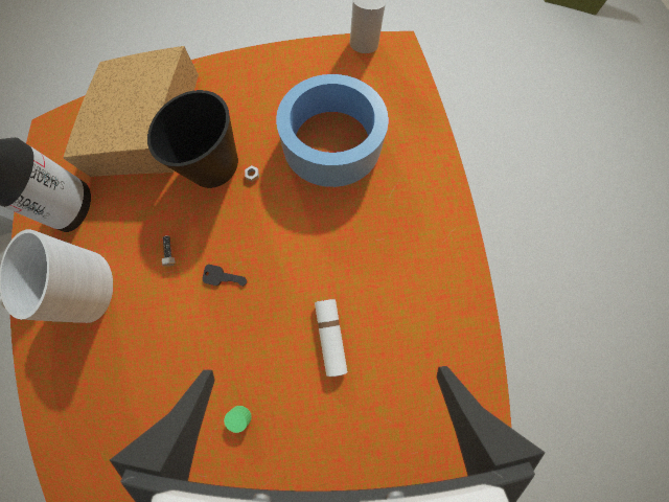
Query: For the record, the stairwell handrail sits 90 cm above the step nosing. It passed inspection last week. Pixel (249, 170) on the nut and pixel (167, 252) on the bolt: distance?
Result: 11.2 cm
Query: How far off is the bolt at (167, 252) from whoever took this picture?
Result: 30 cm
